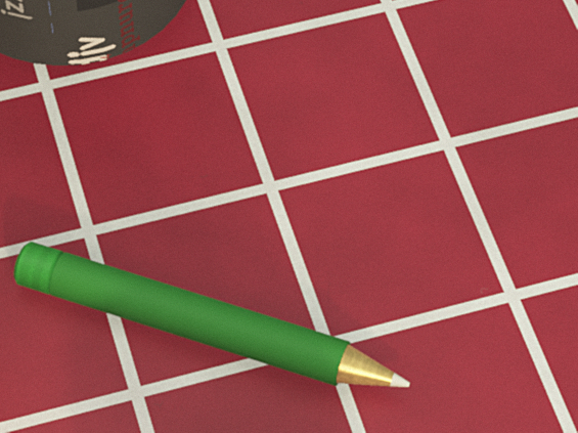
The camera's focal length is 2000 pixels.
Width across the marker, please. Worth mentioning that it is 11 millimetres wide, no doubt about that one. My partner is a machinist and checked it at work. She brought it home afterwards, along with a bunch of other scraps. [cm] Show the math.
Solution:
Real size = 1.1 cm (as stated)
So the width is 1.1 cm.
